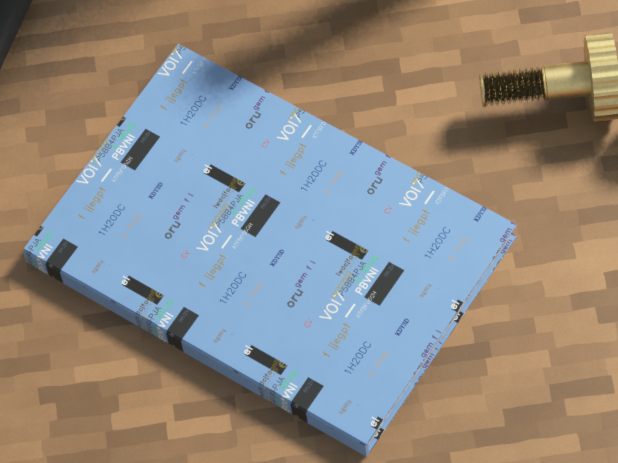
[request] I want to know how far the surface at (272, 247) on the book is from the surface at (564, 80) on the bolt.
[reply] roughly 0.5 ft
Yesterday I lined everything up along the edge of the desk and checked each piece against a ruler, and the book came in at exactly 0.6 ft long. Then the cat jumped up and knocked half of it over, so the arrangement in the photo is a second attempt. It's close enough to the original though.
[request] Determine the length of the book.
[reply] Using the given value, 0.6 ft.
